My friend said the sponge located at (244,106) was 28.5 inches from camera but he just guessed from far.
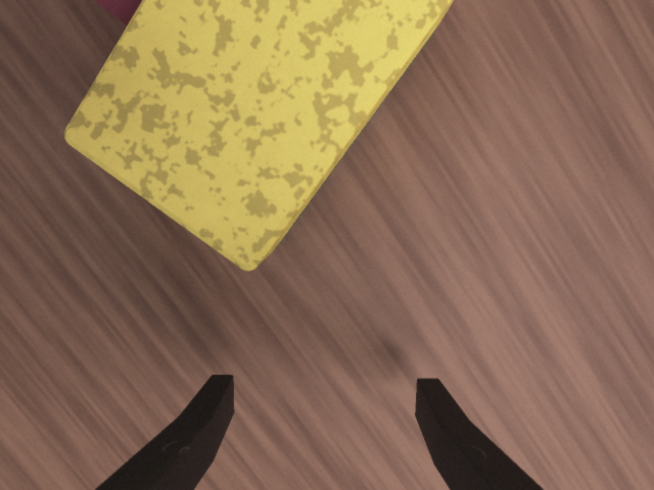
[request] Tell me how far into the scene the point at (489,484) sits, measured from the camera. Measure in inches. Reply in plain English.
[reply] It's 3.3 inches away.
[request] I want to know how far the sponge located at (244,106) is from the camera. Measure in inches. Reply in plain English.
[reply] I'd say 4 inches.
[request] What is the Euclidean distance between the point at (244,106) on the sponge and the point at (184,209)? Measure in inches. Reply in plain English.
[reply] My estimate is 1.3 inches.
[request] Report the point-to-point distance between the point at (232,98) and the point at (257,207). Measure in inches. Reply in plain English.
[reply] Around 1.2 inches, point to point.
